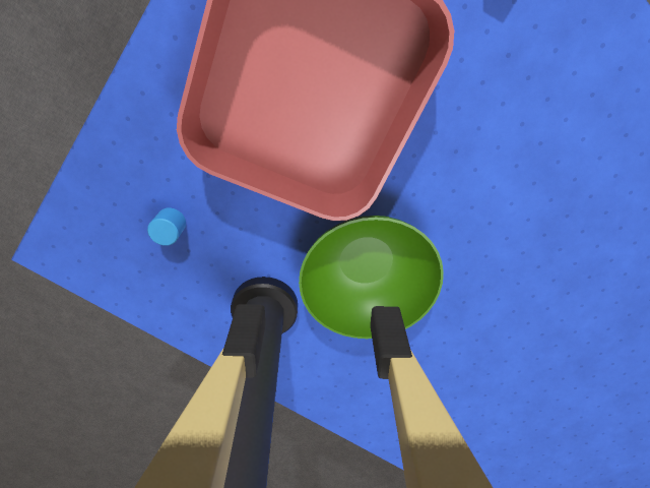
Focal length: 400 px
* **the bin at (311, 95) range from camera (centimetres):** 42
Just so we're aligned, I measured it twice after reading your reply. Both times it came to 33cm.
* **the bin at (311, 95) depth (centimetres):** 33
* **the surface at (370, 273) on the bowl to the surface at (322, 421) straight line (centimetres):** 23
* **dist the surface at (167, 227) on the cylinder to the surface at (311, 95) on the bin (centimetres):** 17
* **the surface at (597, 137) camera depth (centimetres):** 35
